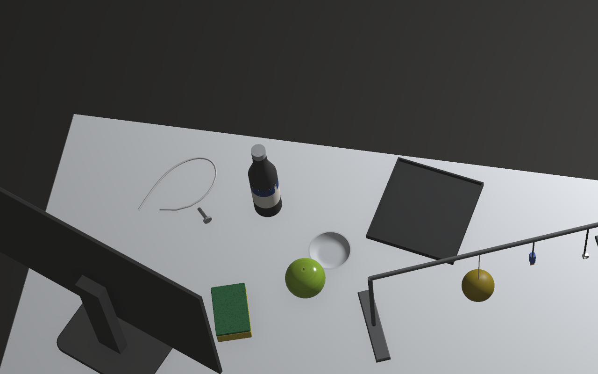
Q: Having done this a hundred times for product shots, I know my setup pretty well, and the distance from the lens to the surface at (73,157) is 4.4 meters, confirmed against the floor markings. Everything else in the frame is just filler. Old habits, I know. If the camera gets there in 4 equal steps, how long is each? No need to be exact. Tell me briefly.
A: It works out to 1.1 meters.
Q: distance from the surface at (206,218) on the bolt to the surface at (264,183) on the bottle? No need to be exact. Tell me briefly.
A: 0.2 meters
